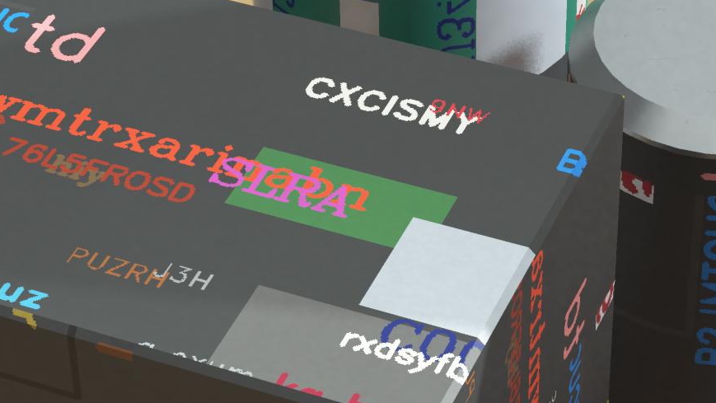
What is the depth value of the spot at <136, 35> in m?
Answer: 0.315 meters
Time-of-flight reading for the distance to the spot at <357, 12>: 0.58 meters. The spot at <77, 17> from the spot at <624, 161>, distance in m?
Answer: 0.152 meters
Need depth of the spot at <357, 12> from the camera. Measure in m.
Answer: 0.58 meters
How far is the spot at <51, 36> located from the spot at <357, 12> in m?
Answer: 0.27 meters
